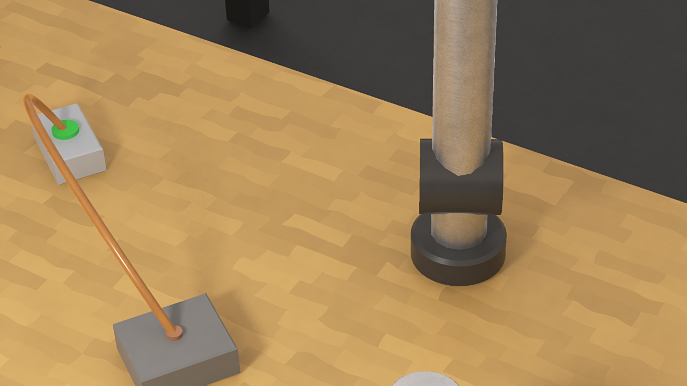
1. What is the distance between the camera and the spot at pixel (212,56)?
6 ft
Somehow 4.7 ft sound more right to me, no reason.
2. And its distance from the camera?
6 ft
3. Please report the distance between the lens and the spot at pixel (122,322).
4.7 ft
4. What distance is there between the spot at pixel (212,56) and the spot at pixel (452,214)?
1.6 ft
